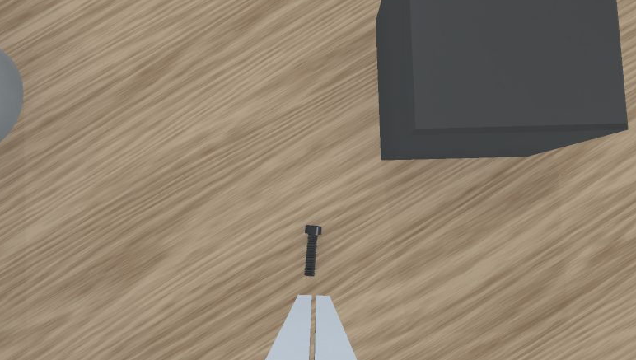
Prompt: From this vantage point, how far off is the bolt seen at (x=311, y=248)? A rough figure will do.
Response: 15cm

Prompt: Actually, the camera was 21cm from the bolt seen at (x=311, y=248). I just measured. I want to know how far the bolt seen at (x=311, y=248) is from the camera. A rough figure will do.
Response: 21cm

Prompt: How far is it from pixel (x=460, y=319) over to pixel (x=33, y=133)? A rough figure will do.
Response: 24cm

